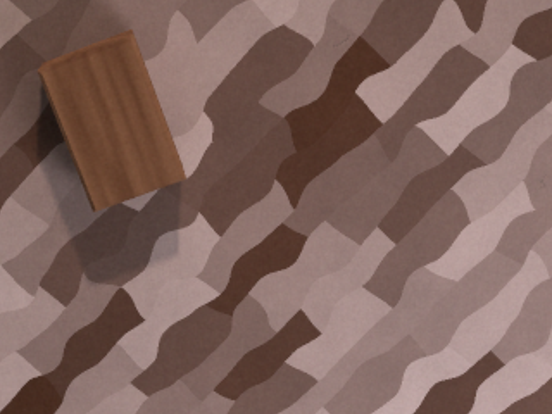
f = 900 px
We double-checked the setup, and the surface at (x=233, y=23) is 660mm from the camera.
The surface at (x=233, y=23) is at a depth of 660mm.
